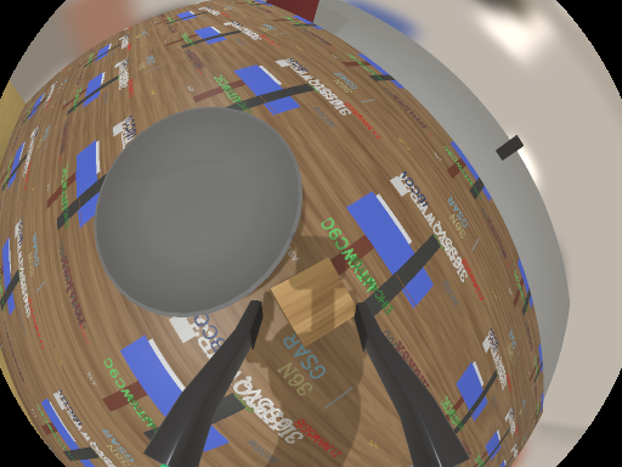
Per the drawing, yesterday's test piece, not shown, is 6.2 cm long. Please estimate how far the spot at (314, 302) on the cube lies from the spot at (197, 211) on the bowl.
approximately 12.5 cm
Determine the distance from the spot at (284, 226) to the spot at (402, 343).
approximately 16 cm
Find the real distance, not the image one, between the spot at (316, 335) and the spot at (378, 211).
approximately 14.1 cm
